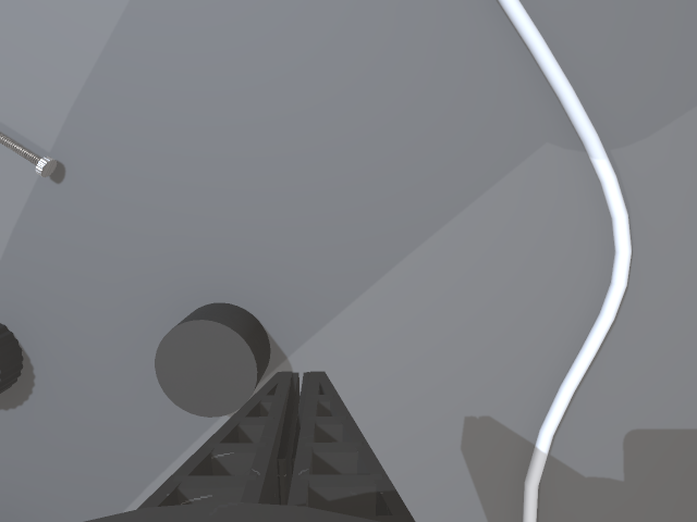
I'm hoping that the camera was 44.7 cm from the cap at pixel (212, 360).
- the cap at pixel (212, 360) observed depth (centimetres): 22.3
